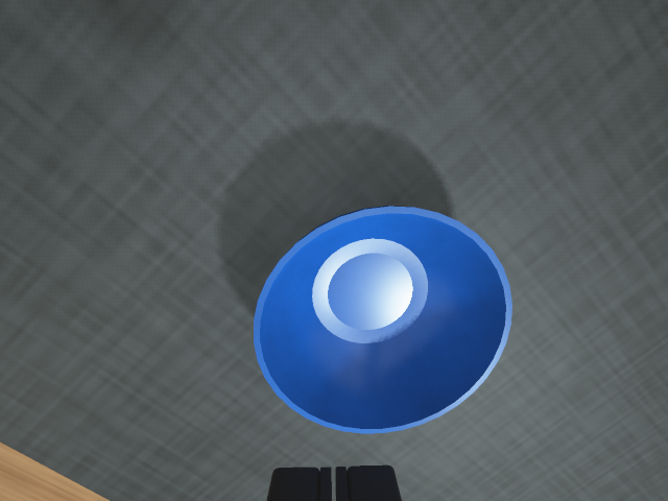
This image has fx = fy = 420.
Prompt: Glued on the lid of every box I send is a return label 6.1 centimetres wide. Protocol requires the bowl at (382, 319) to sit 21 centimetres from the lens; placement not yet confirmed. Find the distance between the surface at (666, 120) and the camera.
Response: ~21.9 centimetres.

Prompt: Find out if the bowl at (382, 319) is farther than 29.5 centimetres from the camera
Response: No.

